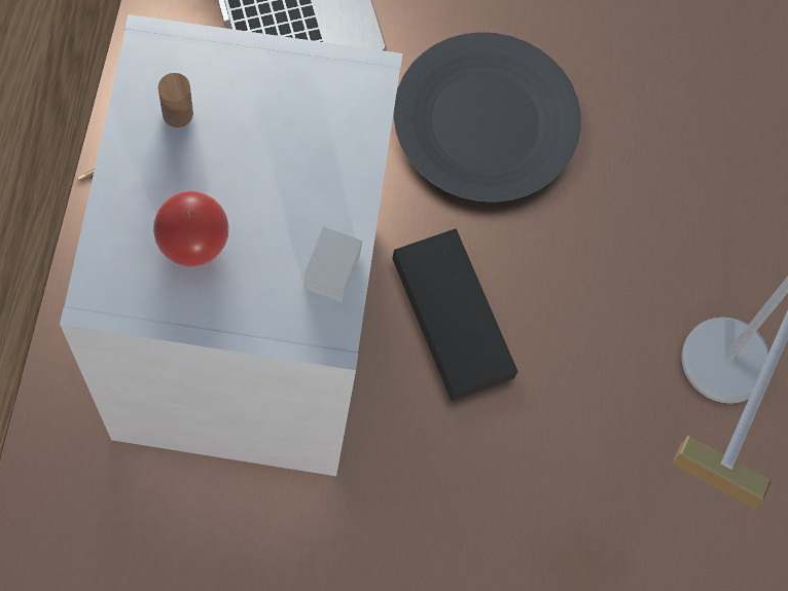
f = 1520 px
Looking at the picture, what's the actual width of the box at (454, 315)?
The box at (454, 315) measures 0.09 m across.
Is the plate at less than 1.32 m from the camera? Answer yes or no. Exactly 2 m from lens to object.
No
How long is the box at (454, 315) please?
The true length of the box at (454, 315), not its pixel size, is 0.2 m.
